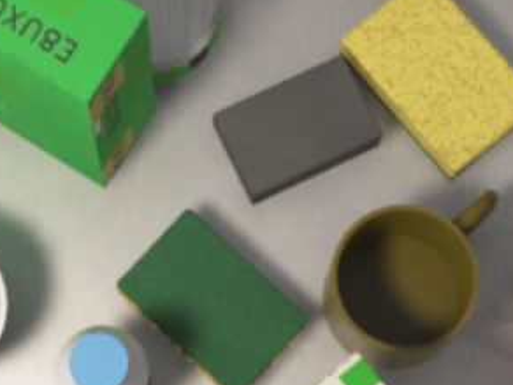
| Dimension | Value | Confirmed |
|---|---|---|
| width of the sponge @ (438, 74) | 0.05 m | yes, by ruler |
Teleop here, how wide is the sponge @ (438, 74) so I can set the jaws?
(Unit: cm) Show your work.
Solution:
Actual span = 5.0 cm (from the question)
Answer: 5.0 cm
